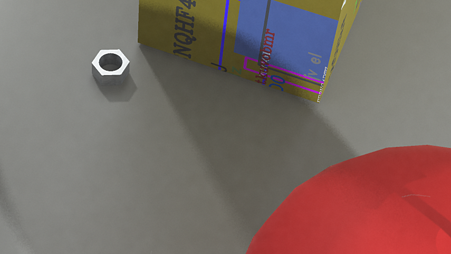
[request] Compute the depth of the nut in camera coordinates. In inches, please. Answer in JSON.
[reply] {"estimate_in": 13.1}
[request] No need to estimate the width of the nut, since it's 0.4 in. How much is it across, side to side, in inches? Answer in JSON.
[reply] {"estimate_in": 0.4}
